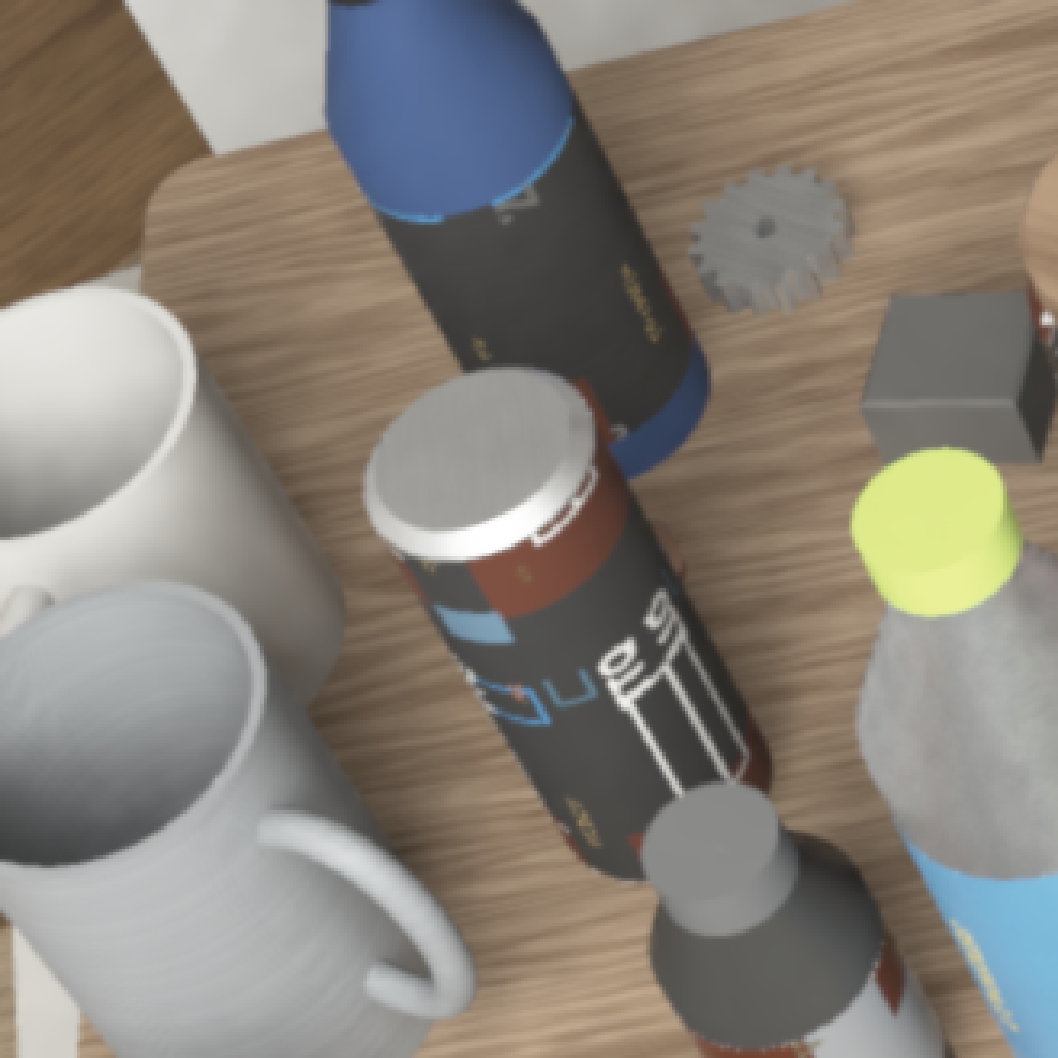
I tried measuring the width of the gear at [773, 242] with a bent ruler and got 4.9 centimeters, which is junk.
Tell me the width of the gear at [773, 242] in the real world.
I'd estimate 4.1 centimeters.

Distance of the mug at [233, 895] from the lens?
The camera is 104.5 centimeters from the mug at [233, 895].

